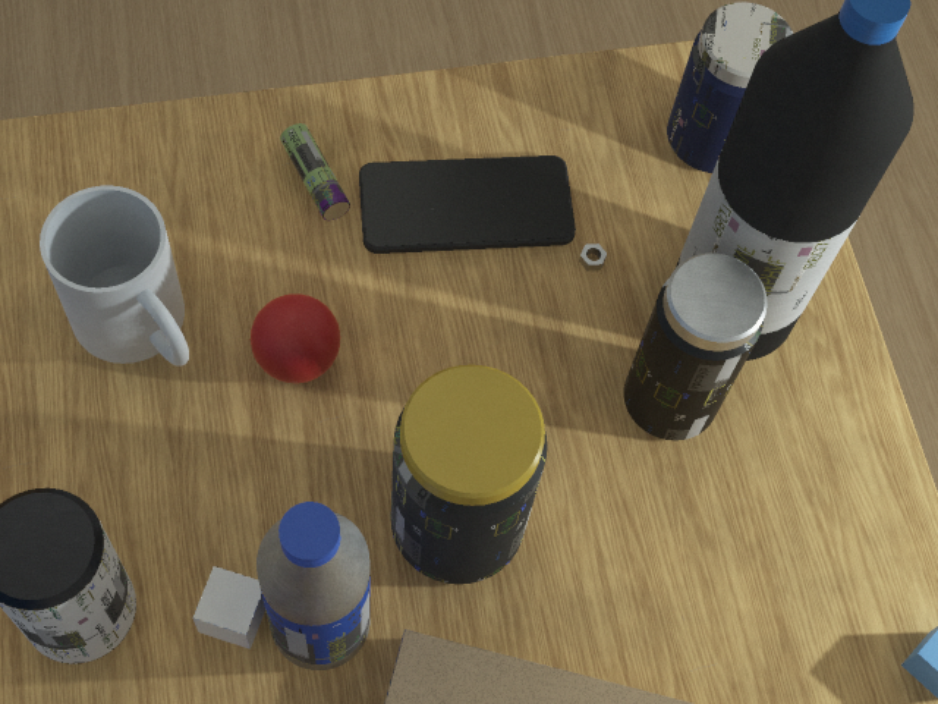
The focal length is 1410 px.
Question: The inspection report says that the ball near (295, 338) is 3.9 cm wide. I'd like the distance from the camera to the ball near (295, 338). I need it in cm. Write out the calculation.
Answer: Physical size = 3.9 cm (from the question)
Edges: (251, 338), (339, 338)
Apparent size = 339 - 251 = 88 px
Depth = focal length × physical size / apparent size = 1410 × 3.9 / 88 = 62.5 cm
